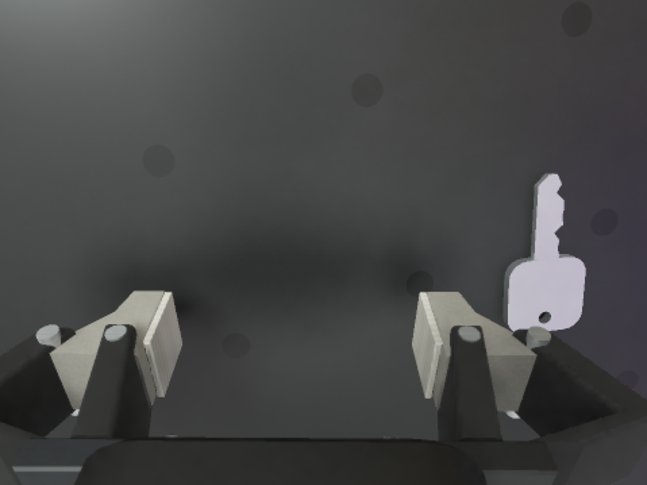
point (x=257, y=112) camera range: 11.9 centimetres
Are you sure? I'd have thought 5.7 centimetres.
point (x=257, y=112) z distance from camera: 11.9 centimetres
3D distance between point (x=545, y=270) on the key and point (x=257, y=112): 9.6 centimetres
